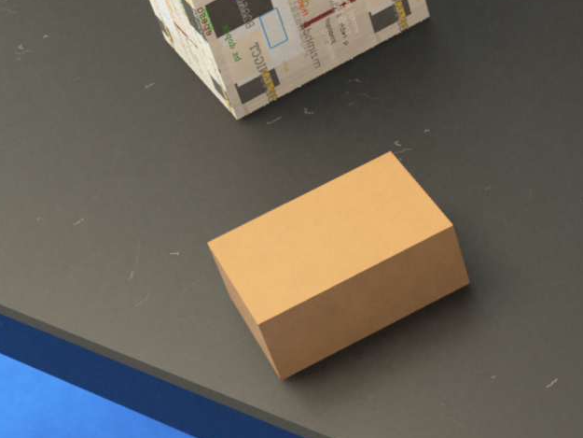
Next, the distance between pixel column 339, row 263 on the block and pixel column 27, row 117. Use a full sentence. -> The vector from pixel column 339, row 263 on the block to pixel column 27, row 117 has a length of 18.8 centimetres.
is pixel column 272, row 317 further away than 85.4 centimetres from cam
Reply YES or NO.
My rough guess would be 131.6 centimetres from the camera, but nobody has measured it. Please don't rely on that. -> NO
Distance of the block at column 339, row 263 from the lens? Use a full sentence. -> Measured from the camera, the block at column 339, row 263 is 45.6 centimetres away.
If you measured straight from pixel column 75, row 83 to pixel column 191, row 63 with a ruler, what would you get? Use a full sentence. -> The distance from pixel column 75, row 83 to pixel column 191, row 63 is 5 centimetres.
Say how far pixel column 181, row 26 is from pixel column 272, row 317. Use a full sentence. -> A string stretched from pixel column 181, row 26 to pixel column 272, row 317 would measure 15.6 centimetres.
